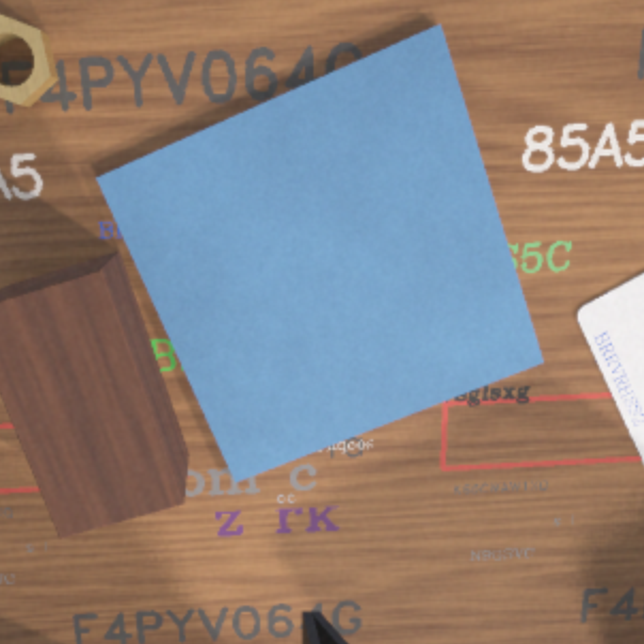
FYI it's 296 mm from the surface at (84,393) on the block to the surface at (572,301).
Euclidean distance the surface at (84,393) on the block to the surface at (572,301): 296 mm
